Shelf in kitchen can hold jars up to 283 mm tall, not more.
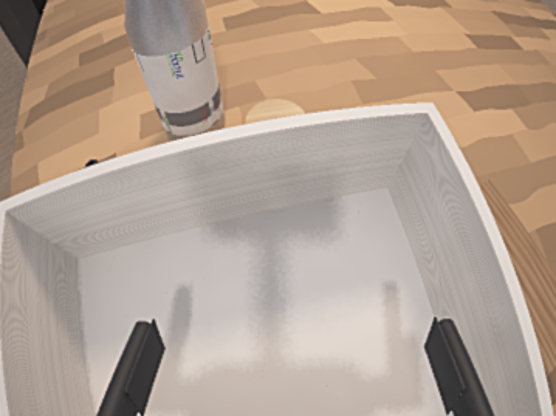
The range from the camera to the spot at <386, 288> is 182 mm.
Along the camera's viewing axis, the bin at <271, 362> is 164 mm out.
